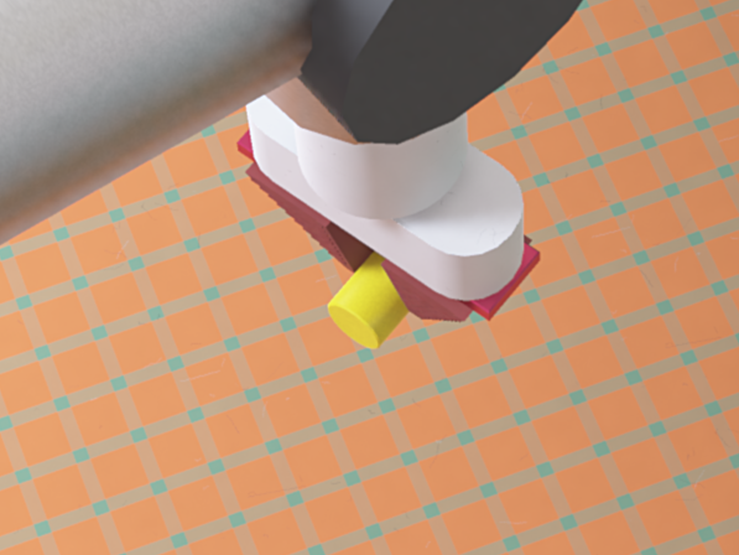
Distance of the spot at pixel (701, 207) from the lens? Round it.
about 45 inches
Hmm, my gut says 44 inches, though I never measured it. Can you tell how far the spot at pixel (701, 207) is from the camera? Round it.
about 45 inches
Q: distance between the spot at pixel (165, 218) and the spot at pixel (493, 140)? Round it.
about 5 inches
